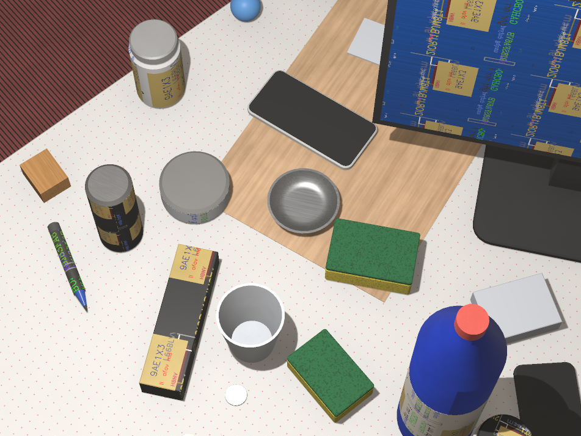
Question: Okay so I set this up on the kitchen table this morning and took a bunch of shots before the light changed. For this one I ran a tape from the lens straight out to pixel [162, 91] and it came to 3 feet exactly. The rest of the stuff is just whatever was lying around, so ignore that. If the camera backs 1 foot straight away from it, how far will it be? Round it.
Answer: 4 feet

